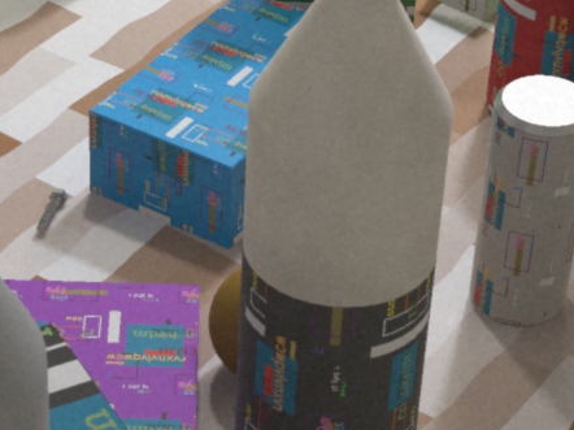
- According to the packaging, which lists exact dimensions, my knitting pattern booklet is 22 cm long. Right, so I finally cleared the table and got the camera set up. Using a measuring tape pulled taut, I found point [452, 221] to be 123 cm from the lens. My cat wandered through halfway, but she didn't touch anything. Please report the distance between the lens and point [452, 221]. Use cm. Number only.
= 123
